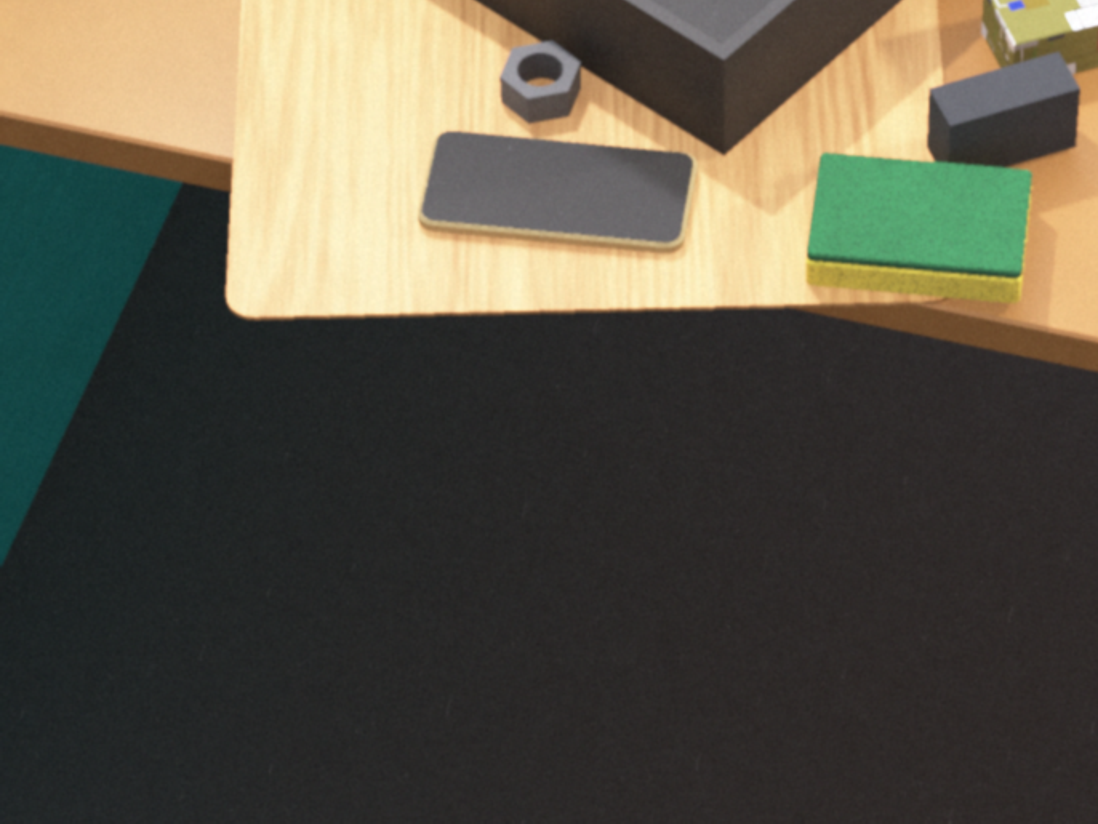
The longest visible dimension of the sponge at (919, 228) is 0.11 m.
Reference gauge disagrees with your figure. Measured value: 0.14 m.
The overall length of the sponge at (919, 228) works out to 0.14 m.
